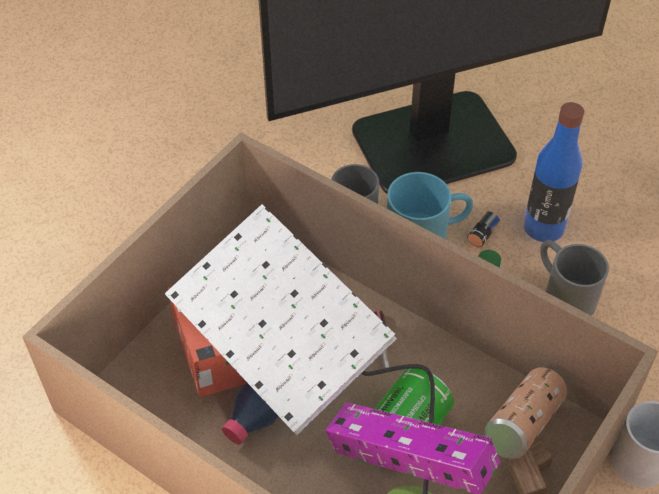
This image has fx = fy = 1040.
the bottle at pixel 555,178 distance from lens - 138.6 cm
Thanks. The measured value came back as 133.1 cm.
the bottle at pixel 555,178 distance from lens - 133.1 cm
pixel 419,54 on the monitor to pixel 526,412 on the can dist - 51 cm
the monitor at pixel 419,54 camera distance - 139.1 cm
